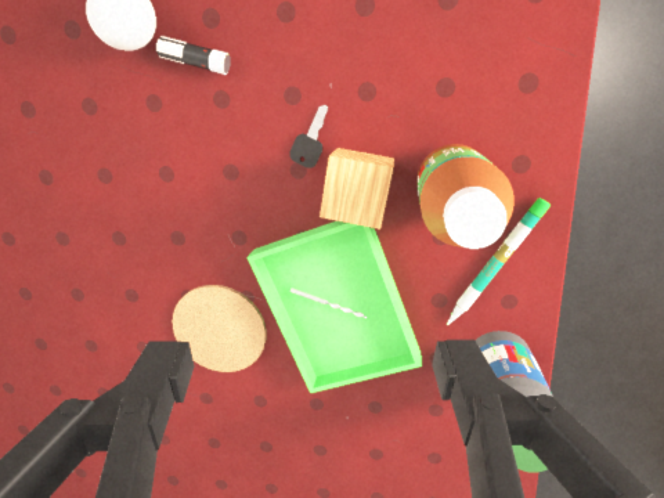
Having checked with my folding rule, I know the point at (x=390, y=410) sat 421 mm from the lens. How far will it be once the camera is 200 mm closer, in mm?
221
